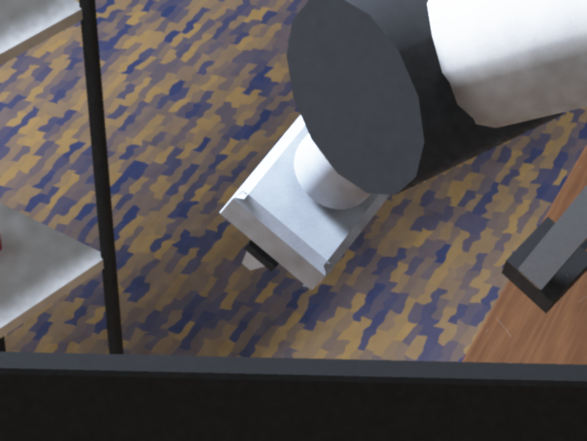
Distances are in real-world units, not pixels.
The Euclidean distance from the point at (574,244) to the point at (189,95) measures 201.5 centimetres.
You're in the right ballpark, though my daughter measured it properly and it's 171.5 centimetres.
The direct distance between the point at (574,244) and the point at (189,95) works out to 171.5 centimetres.
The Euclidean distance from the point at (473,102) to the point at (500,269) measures 163.7 centimetres.
